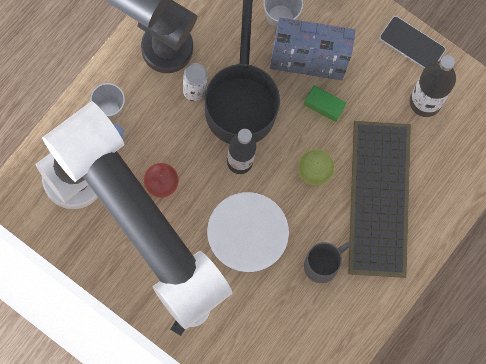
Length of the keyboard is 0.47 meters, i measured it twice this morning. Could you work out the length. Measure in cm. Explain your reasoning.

True size = 47.0 cm (your figure)
No estimate is needed, so the answer is 47.0 cm.
